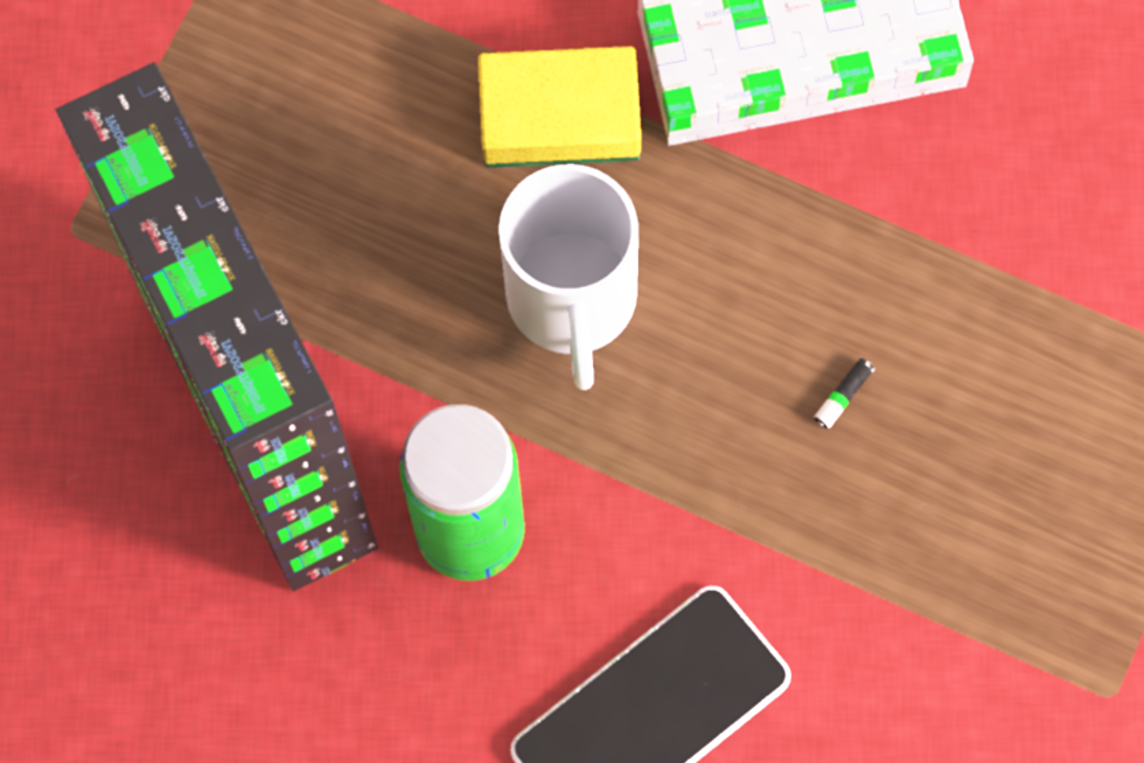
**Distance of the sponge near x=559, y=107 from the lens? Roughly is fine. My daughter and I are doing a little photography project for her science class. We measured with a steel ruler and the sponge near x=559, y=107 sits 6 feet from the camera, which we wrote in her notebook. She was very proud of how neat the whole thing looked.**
6 feet

